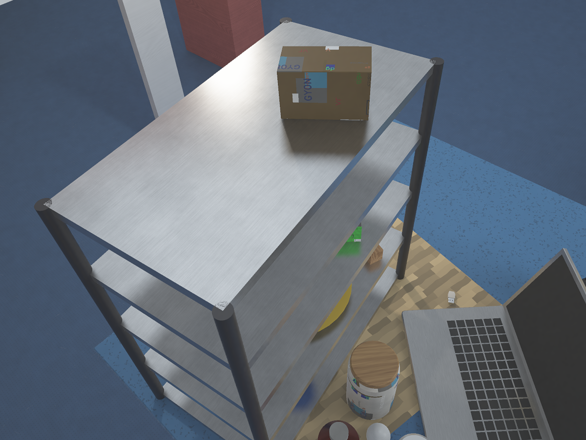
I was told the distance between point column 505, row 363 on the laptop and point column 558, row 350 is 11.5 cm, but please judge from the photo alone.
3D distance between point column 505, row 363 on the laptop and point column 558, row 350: 11.4 cm
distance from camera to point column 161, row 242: 53.8 cm
